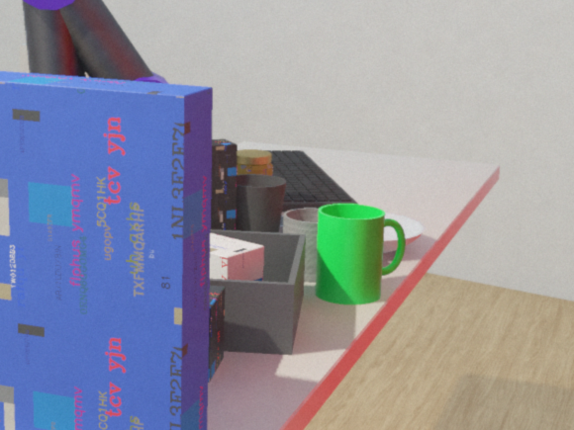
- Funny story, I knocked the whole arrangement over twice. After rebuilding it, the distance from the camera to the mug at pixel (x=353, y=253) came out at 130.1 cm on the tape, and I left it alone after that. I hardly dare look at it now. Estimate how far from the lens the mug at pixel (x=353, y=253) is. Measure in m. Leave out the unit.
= 1.301
